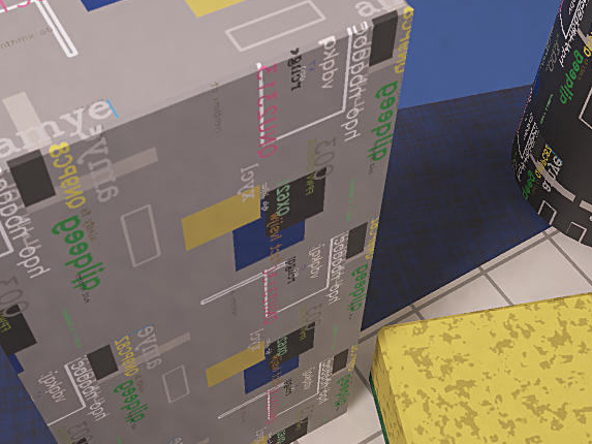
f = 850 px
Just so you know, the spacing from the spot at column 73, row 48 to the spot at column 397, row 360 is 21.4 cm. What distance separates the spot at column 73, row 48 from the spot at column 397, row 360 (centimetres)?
21.4 cm.

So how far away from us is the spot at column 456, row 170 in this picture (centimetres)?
Around 47.6 cm.

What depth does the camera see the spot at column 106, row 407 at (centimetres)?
Around 26.4 cm.

